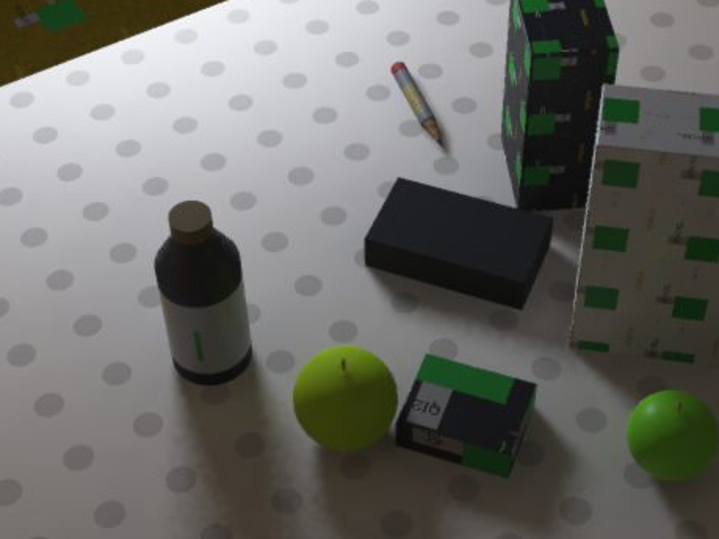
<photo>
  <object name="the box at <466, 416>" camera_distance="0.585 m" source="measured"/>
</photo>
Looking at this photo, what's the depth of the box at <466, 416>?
0.585 m
